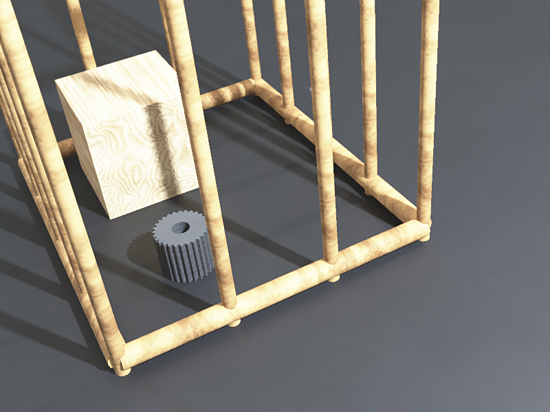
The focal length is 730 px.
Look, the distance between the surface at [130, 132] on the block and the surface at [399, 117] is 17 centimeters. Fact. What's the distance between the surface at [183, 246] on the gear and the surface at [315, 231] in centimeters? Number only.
7.1

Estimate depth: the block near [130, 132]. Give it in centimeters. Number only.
37.3

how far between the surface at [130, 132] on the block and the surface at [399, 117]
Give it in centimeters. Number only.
17

